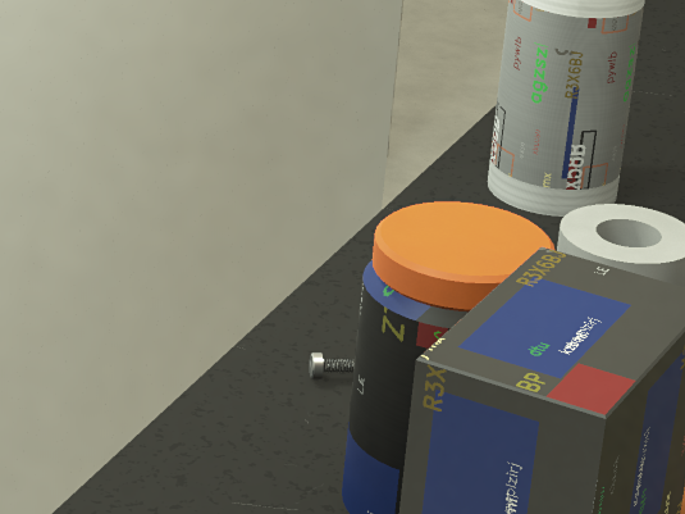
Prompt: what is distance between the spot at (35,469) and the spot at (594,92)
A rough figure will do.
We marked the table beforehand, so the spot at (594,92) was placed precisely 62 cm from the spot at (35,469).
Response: 62 cm

